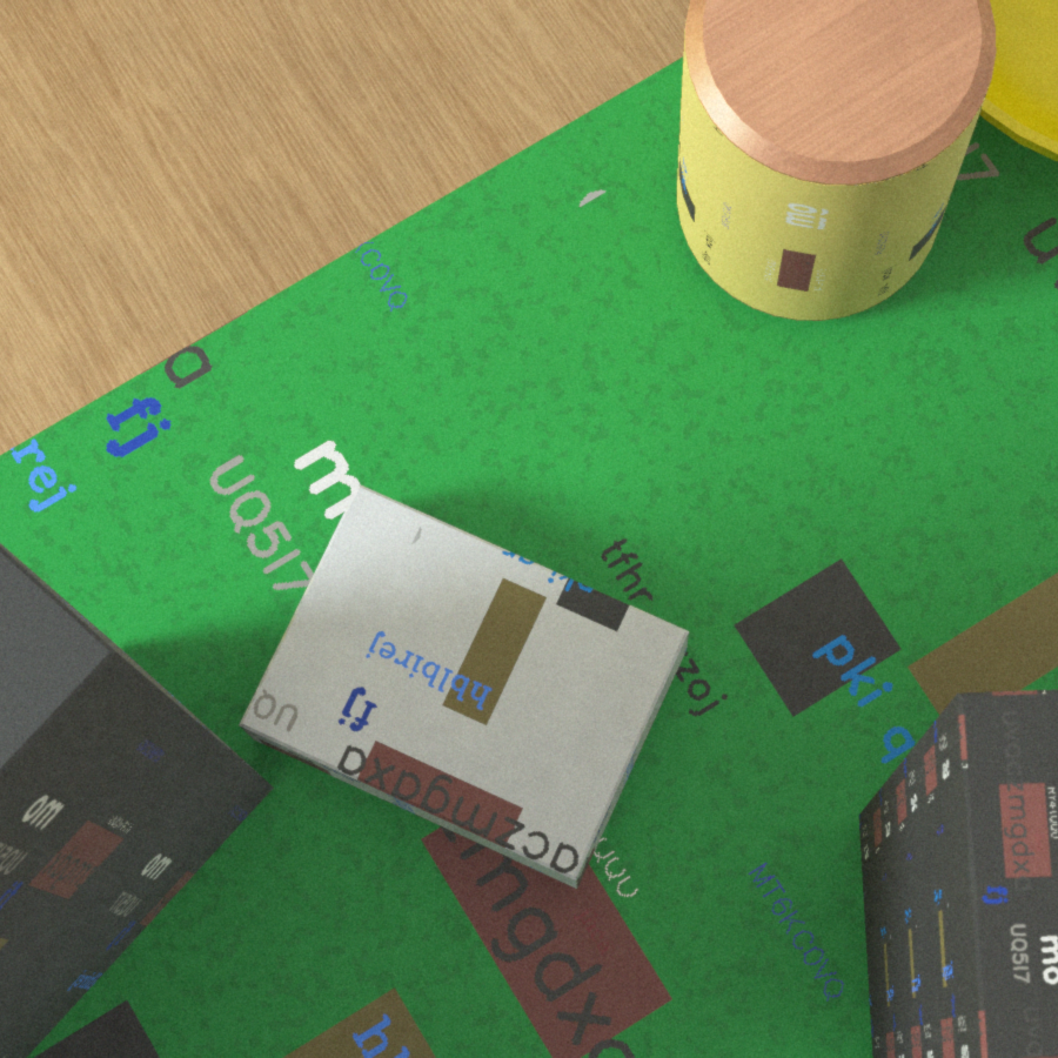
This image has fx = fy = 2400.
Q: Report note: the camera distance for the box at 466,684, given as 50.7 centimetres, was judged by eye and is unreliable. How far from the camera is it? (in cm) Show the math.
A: Real size ≈ 9.6 cm
Edge pixels: (299, 606), (635, 761)
Size in the image = √((635 - 299)² + (761 - 606)²) = 370 px
Depth = focal length × real size / size in the image = 2400 × 9.6 / 370 = 62.3 cm
